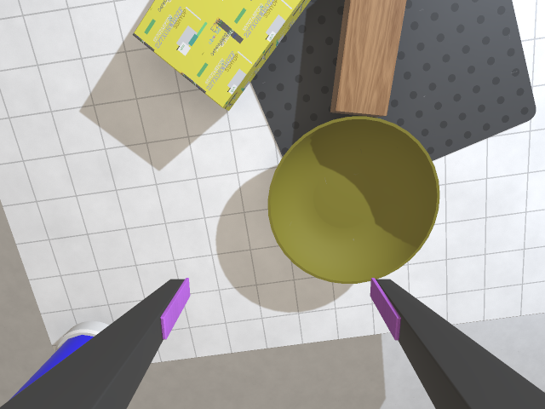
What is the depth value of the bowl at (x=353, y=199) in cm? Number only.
38.7
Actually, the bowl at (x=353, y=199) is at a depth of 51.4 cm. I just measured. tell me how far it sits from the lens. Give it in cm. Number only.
51.4
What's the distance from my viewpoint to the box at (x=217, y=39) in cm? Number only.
39.4
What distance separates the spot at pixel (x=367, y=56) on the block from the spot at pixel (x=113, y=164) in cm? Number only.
41.8
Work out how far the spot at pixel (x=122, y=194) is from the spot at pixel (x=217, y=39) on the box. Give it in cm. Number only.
28.9
